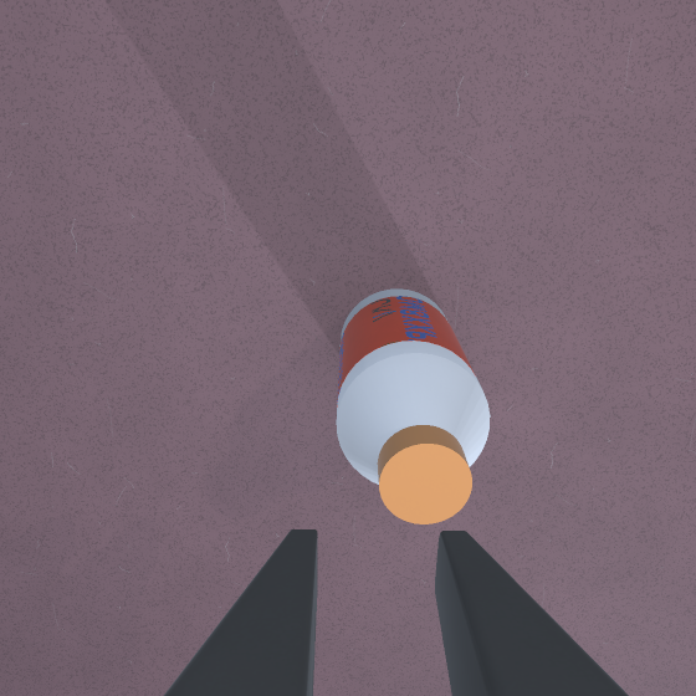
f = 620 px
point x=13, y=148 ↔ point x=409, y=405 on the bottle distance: 9.1 inches
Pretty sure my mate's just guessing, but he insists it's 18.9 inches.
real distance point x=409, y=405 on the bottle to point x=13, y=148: 9.1 inches
